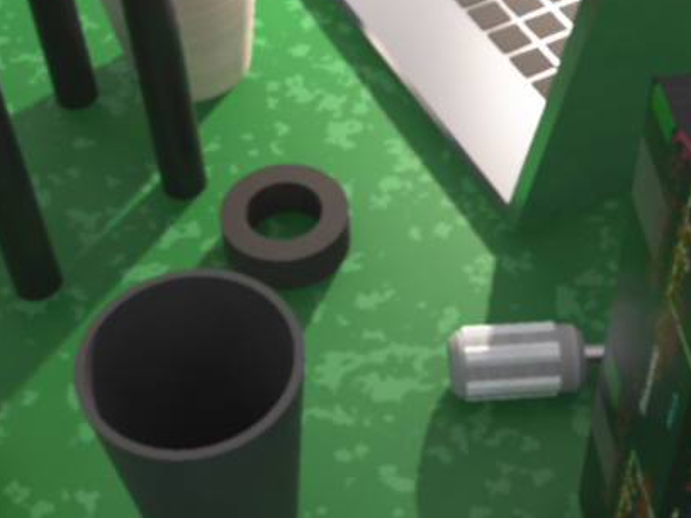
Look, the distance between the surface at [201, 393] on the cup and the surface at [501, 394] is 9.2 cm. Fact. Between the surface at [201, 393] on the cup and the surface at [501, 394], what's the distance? 9.2 cm
